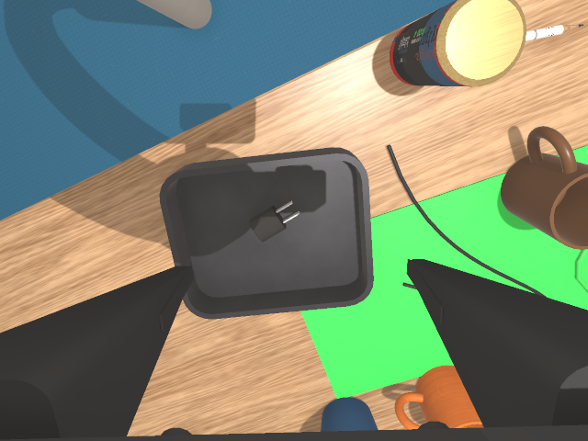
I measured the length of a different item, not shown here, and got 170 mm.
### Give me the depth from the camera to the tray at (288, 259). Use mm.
419

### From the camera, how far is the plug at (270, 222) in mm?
385

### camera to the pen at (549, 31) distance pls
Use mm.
344

